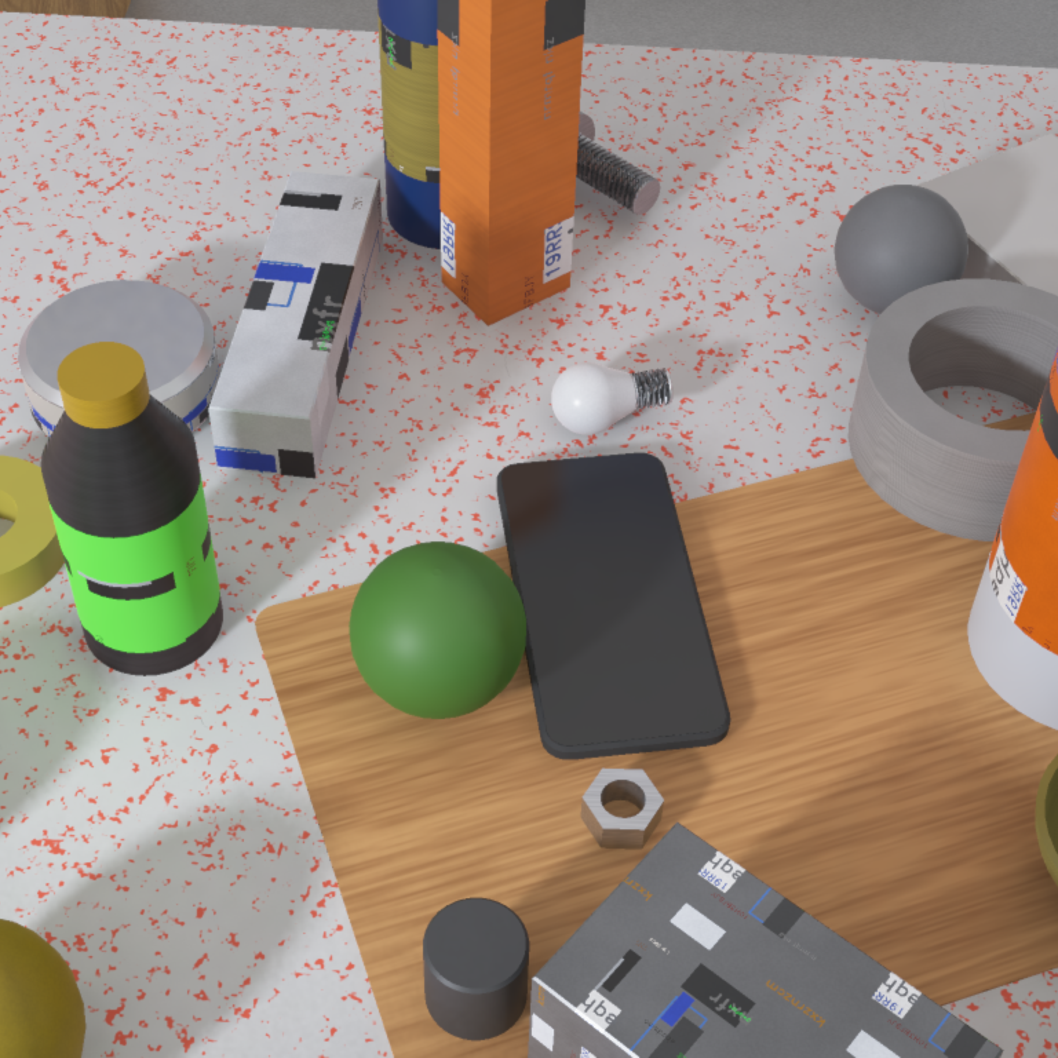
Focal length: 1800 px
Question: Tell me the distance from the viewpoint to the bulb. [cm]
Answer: That's 77.2 cm.

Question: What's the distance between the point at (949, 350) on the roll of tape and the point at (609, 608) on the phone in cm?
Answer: I get 20.7 cm.

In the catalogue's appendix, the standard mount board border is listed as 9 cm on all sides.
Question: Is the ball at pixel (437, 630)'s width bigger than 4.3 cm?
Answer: Yes.

